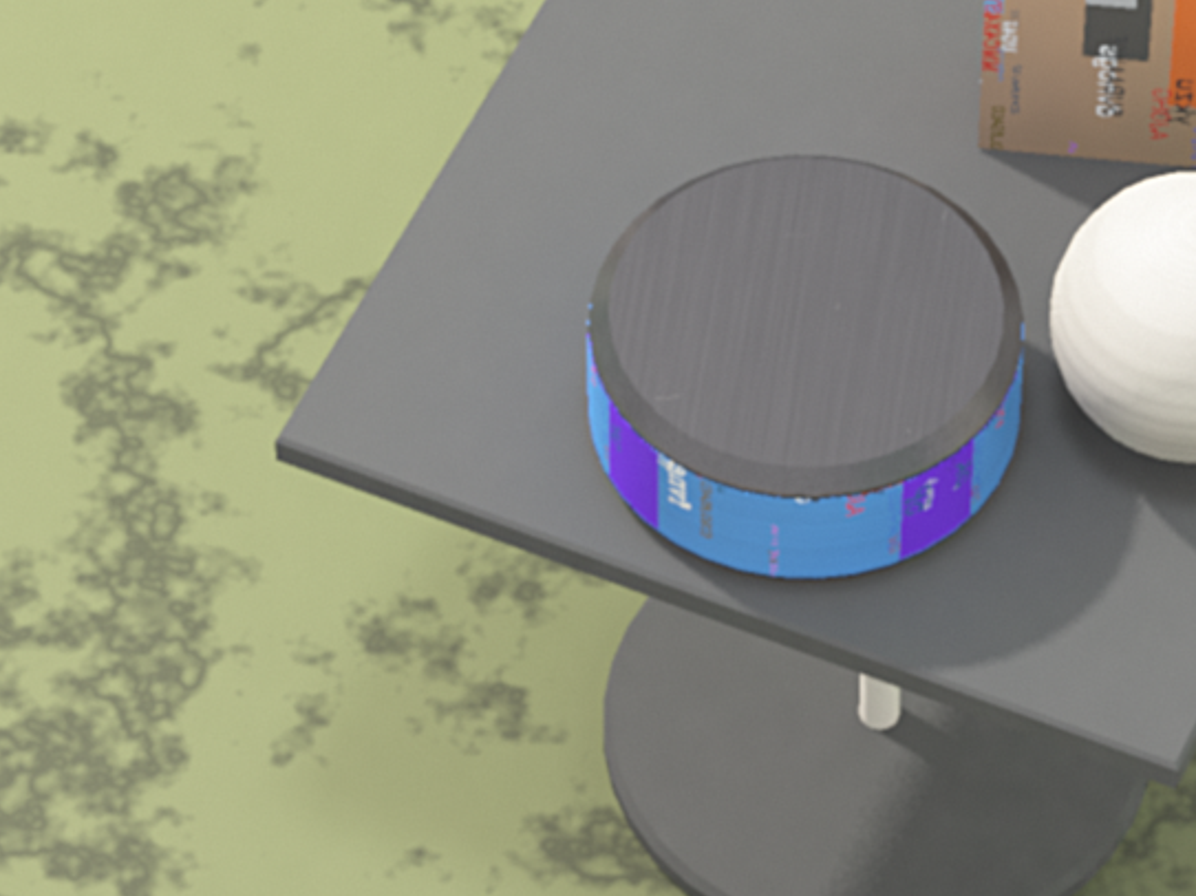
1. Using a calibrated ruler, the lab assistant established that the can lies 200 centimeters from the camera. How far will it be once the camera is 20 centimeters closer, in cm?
180 centimeters
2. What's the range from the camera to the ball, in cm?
199 centimeters
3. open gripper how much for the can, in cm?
11 centimeters
